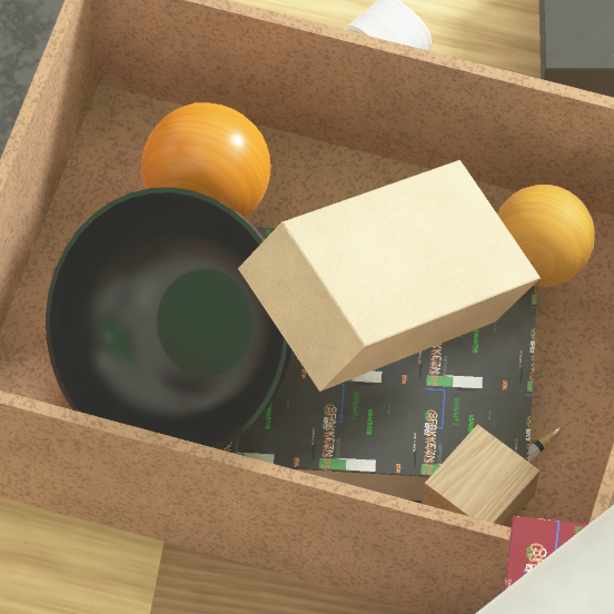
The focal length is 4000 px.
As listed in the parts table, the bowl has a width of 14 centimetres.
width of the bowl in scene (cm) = 14
